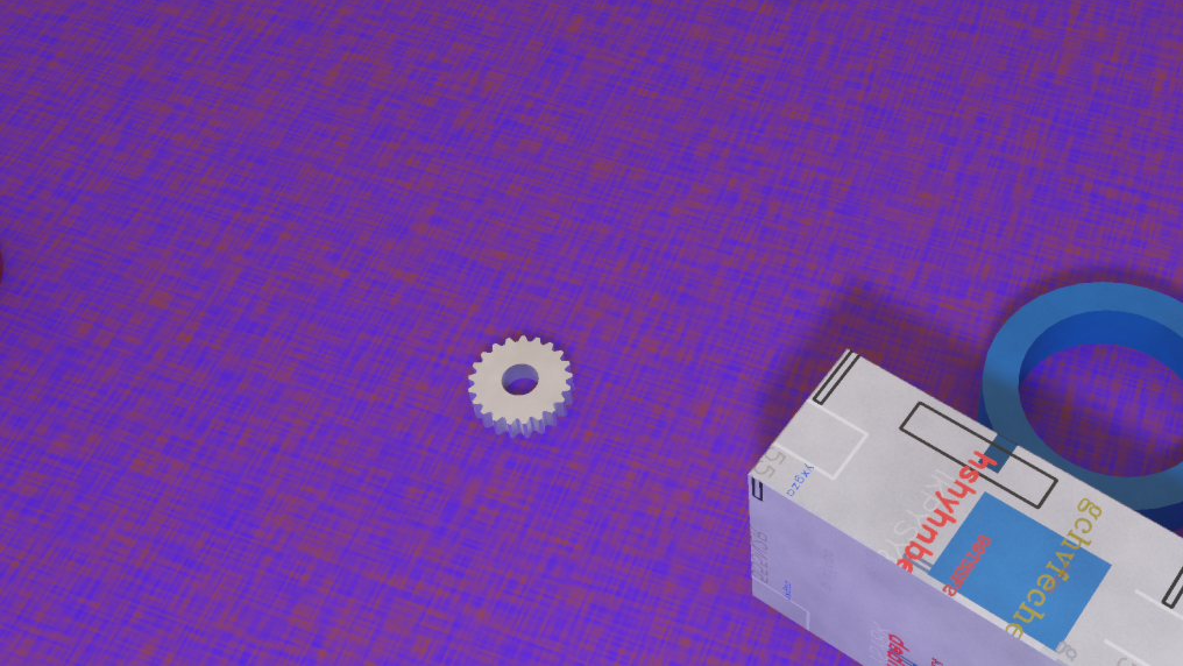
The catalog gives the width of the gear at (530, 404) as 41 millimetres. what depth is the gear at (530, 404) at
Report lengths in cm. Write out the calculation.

Real span = 4.1 cm (from the question)
Edge pixels: (470, 387), (573, 387)
Span in pixels = 573 − 470 = 103 px
Focal length ≈ 1890 px
Distance from the camera = focal length × real span / span in pixels = 1890 × 4.1 / 103 = 75.2 cm
